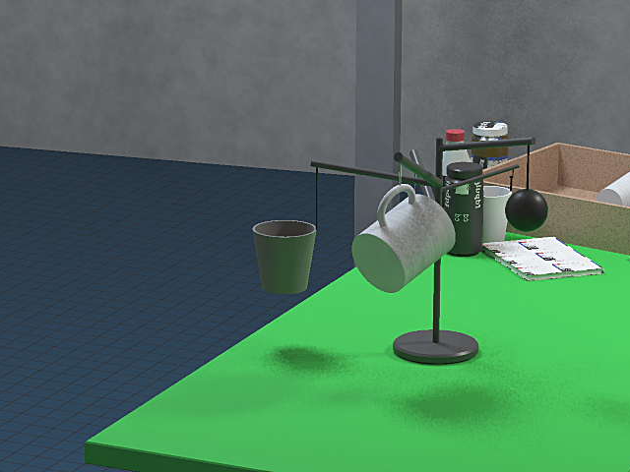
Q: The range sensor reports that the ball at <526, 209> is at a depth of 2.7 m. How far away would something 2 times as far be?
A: 5.4 m.
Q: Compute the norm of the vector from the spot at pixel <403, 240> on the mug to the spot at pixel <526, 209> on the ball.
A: 0.13 m.
